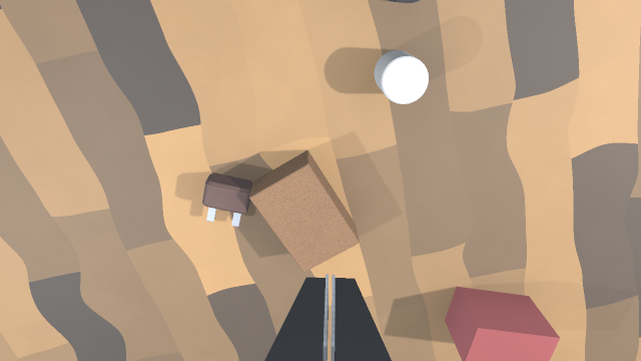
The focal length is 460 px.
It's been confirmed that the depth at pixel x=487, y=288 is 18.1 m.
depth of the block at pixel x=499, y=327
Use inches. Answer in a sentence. That's 16 inches.
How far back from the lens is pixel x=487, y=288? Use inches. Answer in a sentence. I think there's been a mix-up: it looks like 18.1 inches, not 18.1 m.
